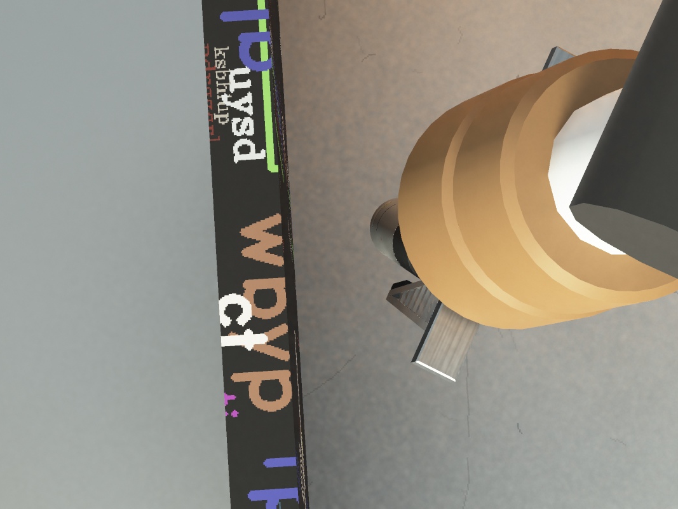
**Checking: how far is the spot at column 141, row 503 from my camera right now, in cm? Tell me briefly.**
Measured from the camera, the spot at column 141, row 503 is 203.4 centimetres away.

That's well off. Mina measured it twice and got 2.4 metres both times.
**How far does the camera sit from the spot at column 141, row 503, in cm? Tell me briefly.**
The camera is separated from the spot at column 141, row 503 by 240 centimetres.

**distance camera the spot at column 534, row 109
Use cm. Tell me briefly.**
The depth of the spot at column 534, row 109 is 94 centimetres.

